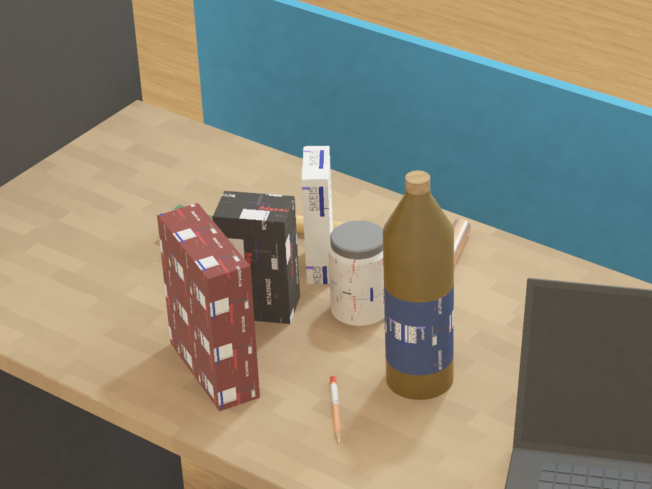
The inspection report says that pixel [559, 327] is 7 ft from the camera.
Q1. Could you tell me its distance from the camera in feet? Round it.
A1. 7 ft

